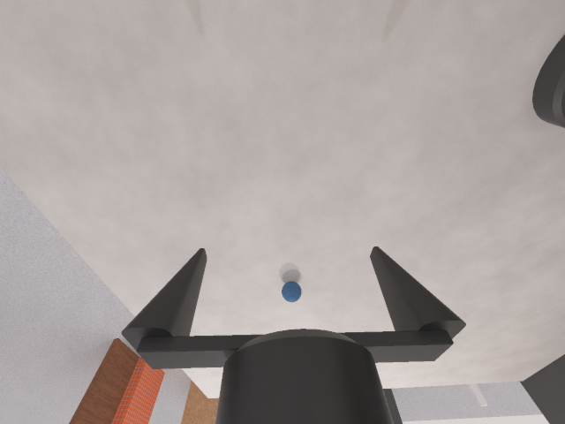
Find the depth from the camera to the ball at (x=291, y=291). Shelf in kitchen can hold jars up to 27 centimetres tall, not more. Depth: 30 centimetres.
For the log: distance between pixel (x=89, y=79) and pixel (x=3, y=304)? ~210.7 centimetres
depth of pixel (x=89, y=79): About 17 centimetres from the camera.
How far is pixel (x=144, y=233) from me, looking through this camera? Somewhere near 26.1 centimetres.
